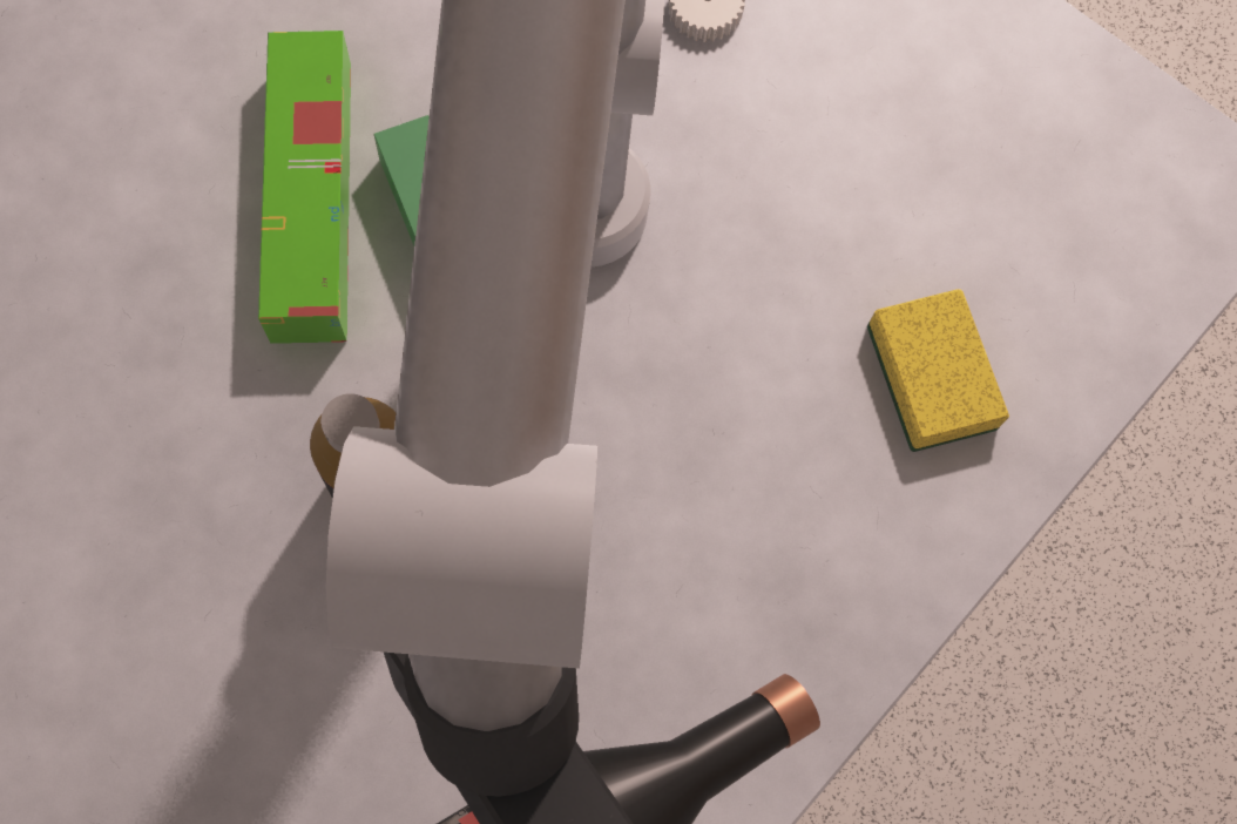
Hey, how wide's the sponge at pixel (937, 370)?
Approximately 62 mm
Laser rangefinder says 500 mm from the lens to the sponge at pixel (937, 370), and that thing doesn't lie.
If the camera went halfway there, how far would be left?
250 mm
